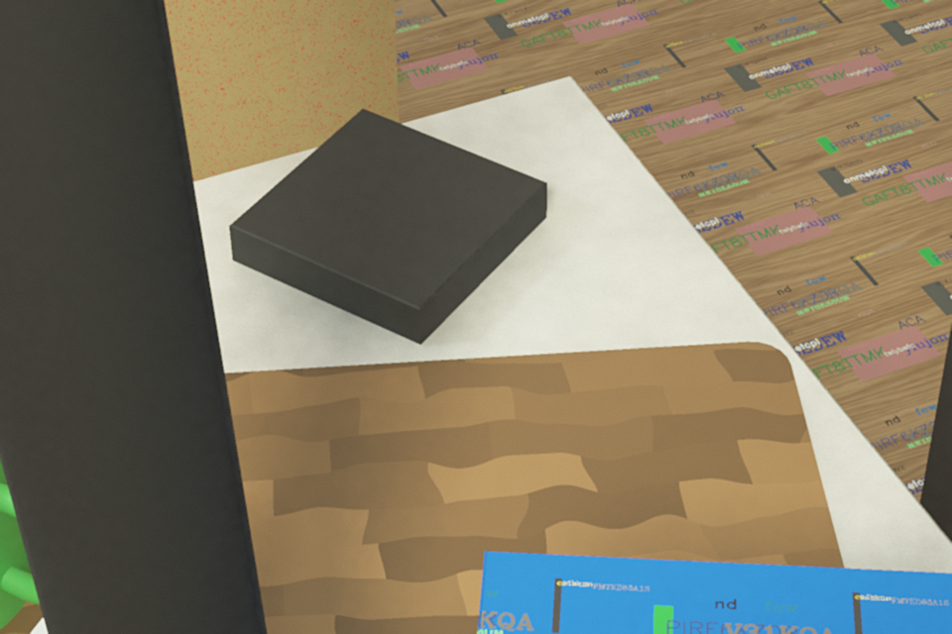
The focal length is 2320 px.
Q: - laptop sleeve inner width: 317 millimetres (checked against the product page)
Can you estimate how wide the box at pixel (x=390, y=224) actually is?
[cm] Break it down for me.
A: Distance from the camera ≈ 102.3 cm
Endpoints: (286, 175), (495, 269)
Span in the image = sqrt((495 - 286)^2 + (269 - 175)^2) = 229 px
Real span = distance from the camera * span in the image / focal length = 102.3 * 229 / 2320 = 10.1 cm
